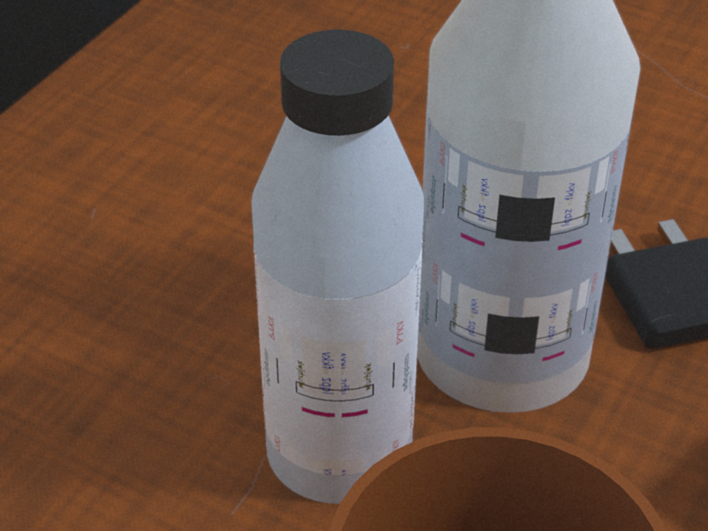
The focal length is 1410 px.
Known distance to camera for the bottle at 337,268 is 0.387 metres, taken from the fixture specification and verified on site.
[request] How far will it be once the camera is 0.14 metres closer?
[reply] That comes to 0.247 metres.
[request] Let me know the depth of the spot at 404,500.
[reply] The camera is 0.355 metres from the spot at 404,500.
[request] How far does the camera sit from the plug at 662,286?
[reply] That's 0.515 metres.
